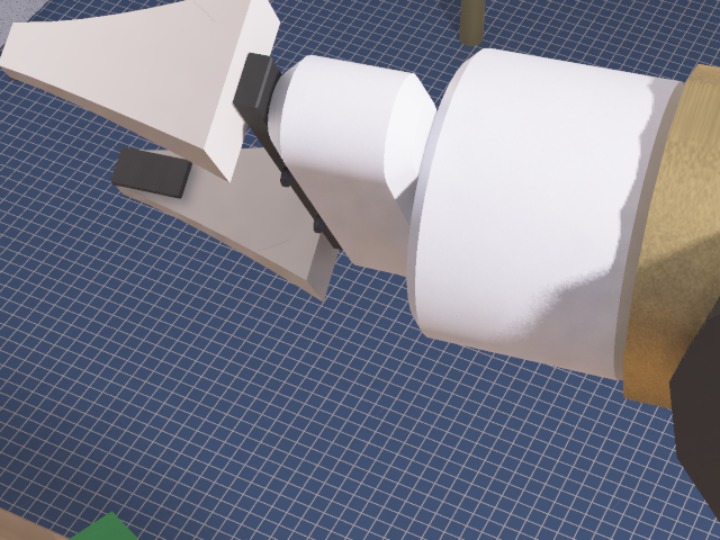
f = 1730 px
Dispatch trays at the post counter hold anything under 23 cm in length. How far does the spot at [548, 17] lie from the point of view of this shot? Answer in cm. 208.9
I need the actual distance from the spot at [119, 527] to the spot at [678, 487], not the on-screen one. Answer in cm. 99.9
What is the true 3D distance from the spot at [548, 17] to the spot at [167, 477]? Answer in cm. 80.4
